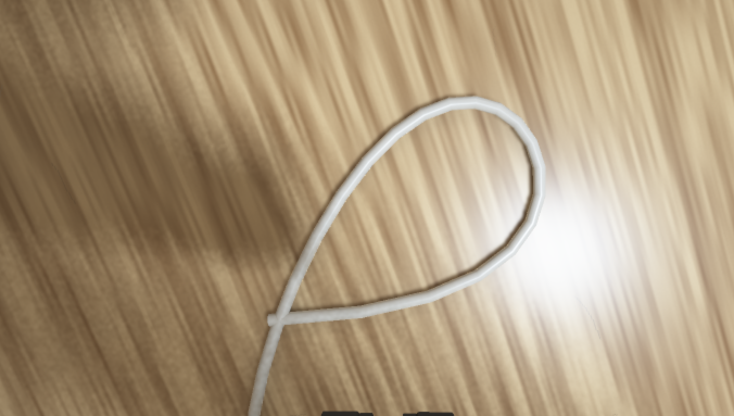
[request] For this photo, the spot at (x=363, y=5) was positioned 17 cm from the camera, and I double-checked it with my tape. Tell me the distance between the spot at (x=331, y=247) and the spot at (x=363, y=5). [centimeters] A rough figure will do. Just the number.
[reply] 8
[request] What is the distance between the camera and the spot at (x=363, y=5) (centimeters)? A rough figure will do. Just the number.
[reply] 17
